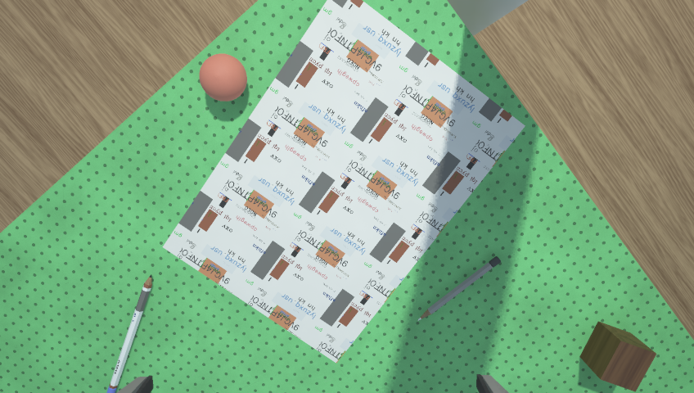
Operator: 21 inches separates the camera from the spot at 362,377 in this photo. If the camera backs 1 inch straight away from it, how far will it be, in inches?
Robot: 22 inches
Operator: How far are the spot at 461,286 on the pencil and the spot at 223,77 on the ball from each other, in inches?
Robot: 13.4 inches
